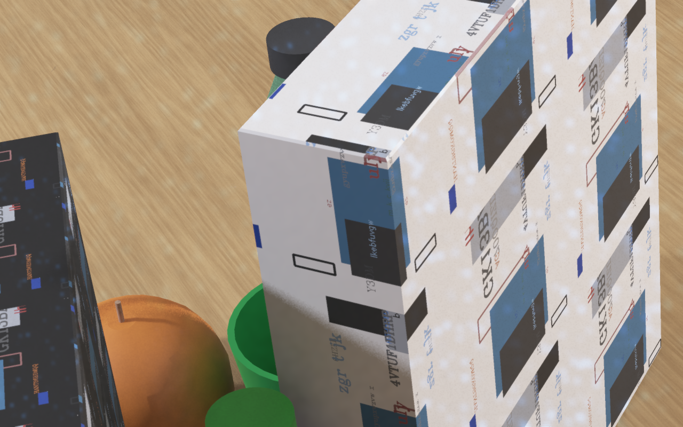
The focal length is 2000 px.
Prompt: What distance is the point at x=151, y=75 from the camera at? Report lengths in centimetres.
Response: Maybe 115 centimetres.

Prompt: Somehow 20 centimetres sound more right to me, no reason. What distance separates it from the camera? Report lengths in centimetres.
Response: Close to 115 centimetres.

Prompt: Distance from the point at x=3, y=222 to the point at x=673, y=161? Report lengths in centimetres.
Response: Around 47 centimetres.

